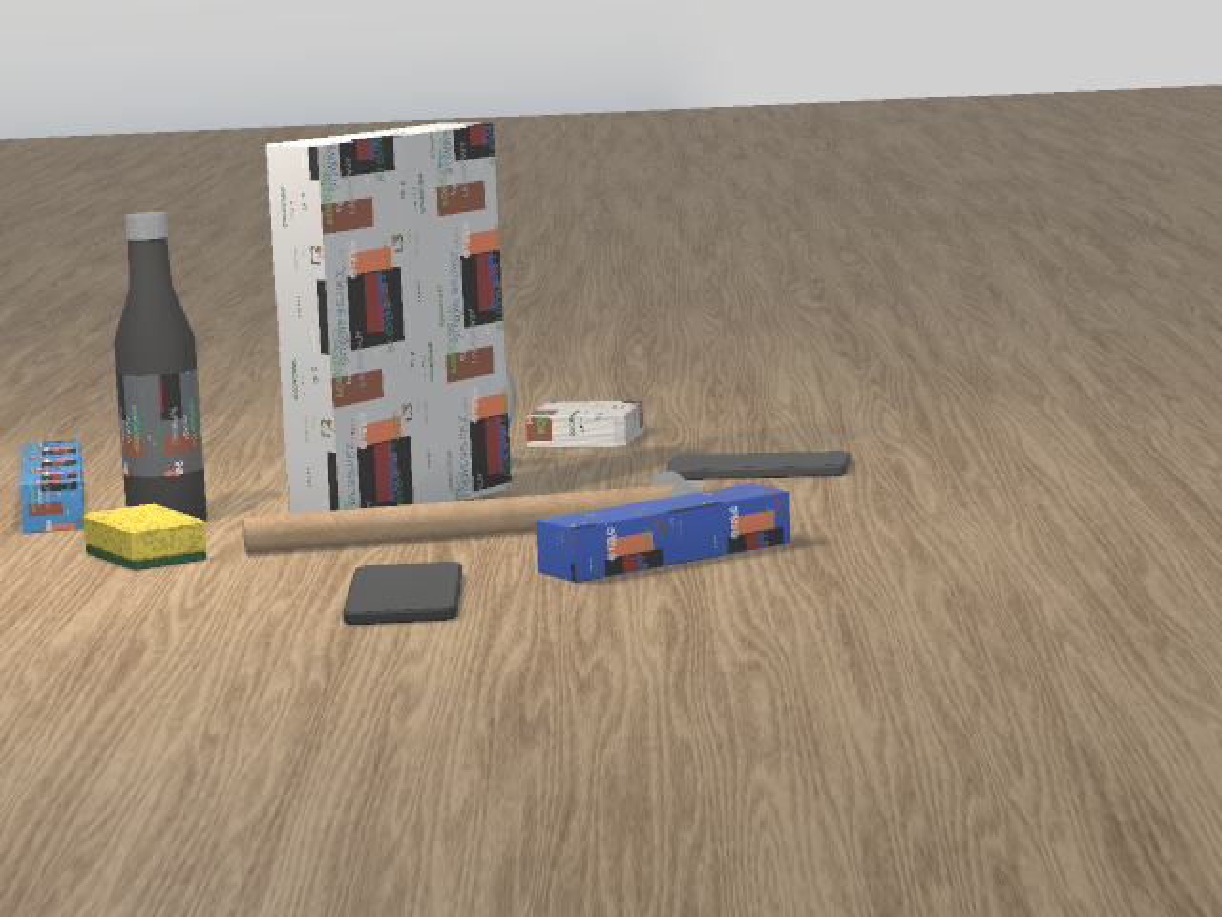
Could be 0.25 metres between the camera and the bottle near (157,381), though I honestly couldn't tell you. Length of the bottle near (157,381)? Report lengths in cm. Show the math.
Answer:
Distance from the camera: about 237.9 cm
Edges: (146, 212), (165, 506)
Apparent size = sqrt((165 - 146)^2 + (506 - 212)^2) = 295 px
Focal length: about 3230 px
Real size = distance from the camera * apparent size / focal length = 237.9 * 295 / 3230 = 21.7 cm
